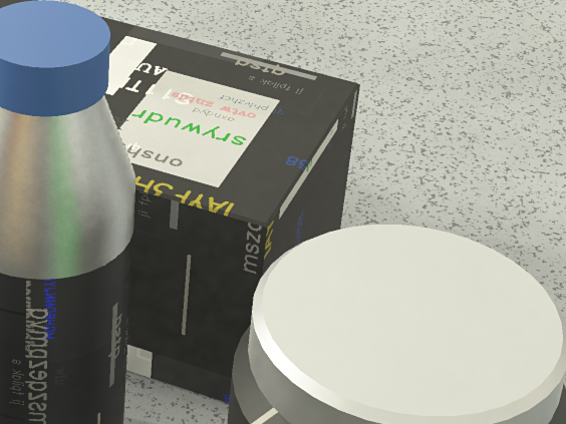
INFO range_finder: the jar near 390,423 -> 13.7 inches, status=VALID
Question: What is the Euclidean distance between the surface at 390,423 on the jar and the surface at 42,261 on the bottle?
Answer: 3.7 inches

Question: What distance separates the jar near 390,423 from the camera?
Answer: 13.7 inches

